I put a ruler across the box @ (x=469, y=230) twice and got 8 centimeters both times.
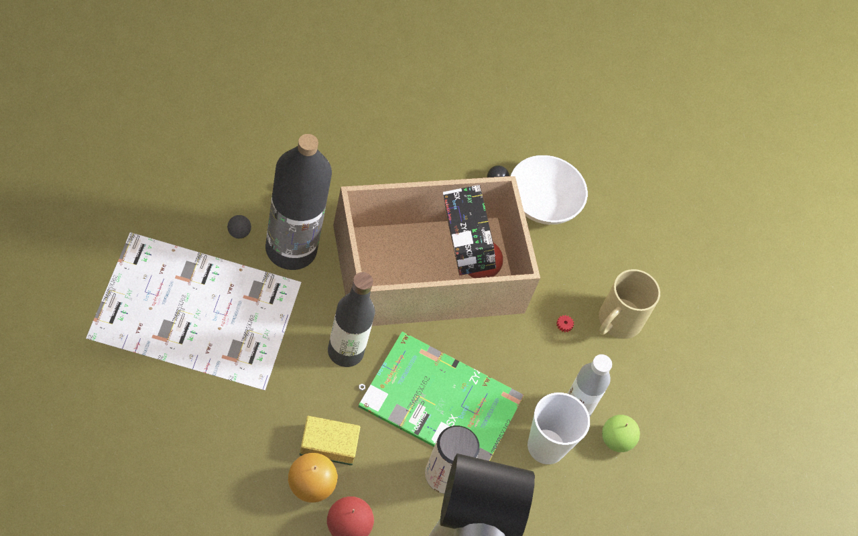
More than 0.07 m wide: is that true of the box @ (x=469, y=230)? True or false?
True.
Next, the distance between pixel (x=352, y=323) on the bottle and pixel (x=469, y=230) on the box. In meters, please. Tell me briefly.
I get 0.34 m.
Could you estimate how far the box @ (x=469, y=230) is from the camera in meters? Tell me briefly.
That's 3.11 m.
